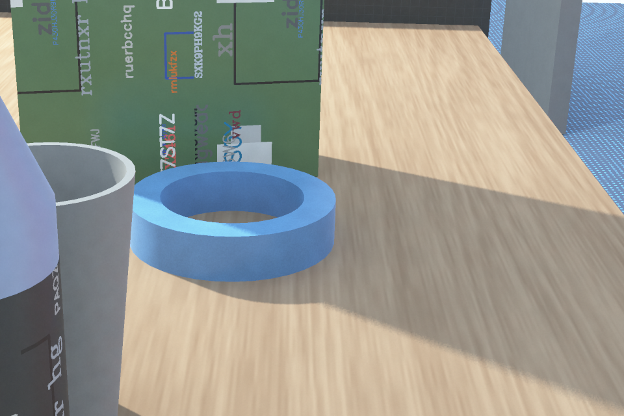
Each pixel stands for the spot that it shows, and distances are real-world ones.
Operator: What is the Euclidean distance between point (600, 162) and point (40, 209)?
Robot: About 2555 mm apart.
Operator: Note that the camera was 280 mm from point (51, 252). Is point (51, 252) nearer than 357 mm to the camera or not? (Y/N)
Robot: Y
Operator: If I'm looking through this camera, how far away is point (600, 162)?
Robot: The camera is 2717 mm from point (600, 162).
